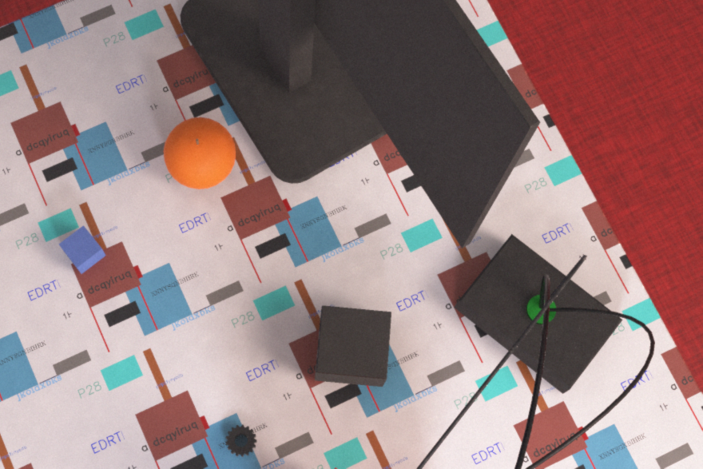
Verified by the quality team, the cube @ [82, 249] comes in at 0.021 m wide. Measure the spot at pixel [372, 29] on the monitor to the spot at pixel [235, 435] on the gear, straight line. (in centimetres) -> approx. 30.6 cm
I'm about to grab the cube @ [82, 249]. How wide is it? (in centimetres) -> 2.1 cm
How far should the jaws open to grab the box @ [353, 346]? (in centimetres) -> approx. 4.6 cm
